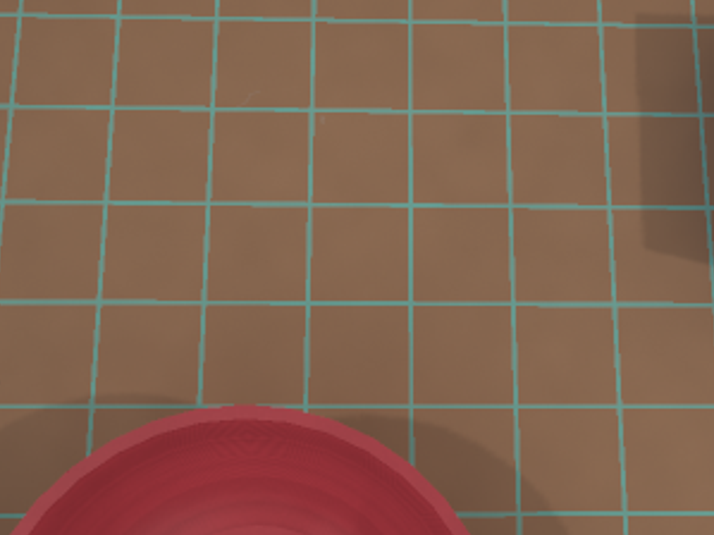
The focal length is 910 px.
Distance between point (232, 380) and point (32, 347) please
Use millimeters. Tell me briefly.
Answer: Approximately 50 millimetres.
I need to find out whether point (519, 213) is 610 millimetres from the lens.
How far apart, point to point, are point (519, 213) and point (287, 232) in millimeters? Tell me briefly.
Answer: Somewhere around 60 millimetres.
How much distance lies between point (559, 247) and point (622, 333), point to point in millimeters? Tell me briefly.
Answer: approx 27 millimetres
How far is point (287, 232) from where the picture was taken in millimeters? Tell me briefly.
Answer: Roughly 236 millimetres from the viewpoint.
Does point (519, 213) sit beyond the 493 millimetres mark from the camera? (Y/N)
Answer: N.
